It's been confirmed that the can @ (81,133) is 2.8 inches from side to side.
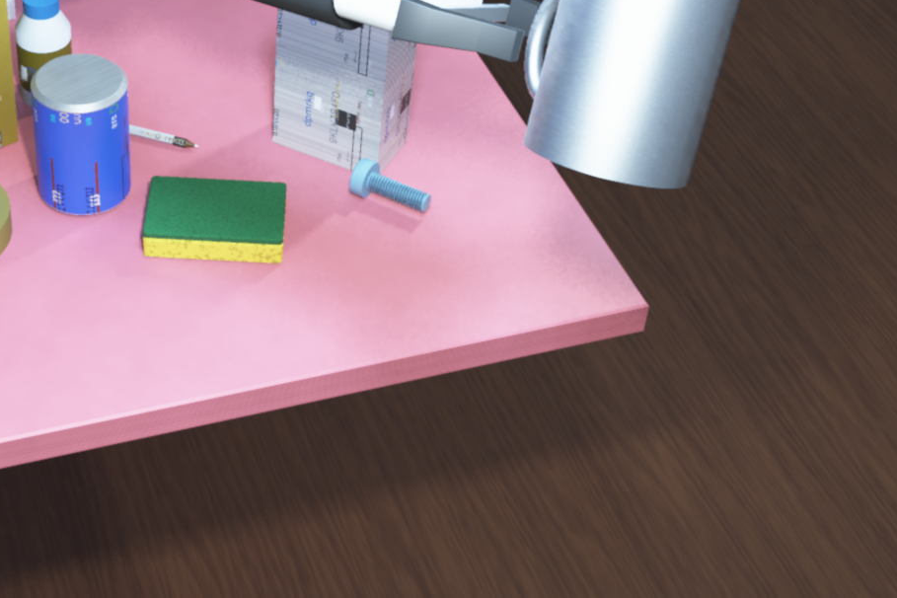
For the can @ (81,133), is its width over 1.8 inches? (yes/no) Yes.
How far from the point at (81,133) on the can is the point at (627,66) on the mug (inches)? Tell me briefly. 21.5 inches
